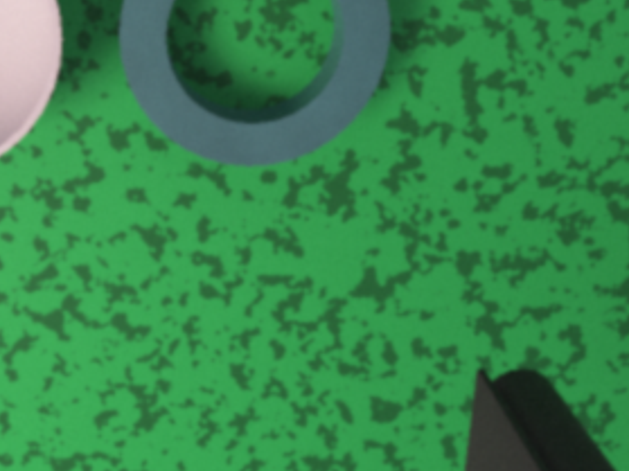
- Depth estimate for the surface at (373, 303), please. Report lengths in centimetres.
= 48.2
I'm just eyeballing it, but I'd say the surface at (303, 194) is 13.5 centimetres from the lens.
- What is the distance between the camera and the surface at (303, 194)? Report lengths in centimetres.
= 45.4
